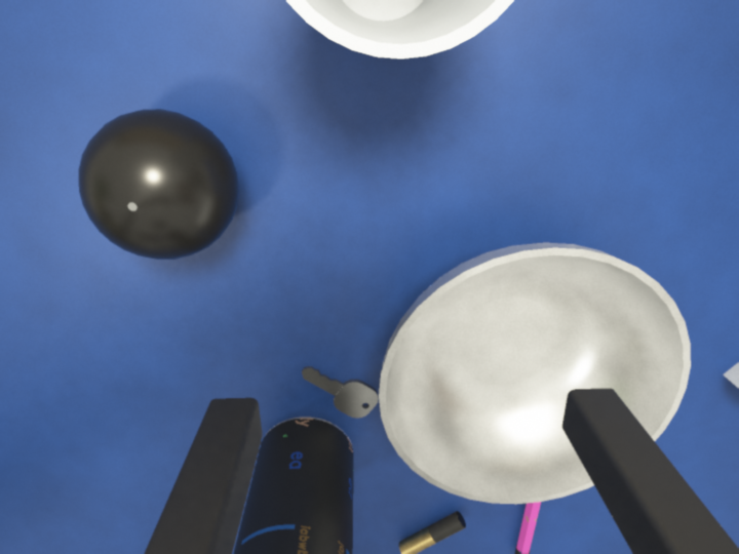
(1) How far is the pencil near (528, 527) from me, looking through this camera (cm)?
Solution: About 30.1cm
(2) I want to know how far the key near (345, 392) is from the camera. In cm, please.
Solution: About 26.3cm
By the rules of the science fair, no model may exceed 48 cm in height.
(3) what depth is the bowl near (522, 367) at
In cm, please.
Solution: About 25.7cm
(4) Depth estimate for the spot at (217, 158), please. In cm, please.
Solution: About 17.8cm
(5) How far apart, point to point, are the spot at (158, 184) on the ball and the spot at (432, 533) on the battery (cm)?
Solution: About 25.8cm
